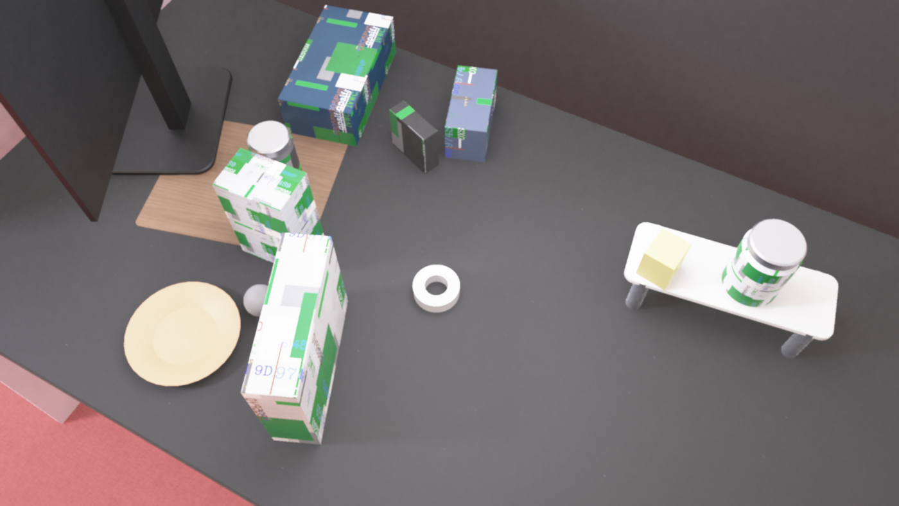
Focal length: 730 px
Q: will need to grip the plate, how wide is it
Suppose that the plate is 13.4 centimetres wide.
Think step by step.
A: Actual size ≈ 13.4 cm (from the question)
So the width is 13.4 cm.
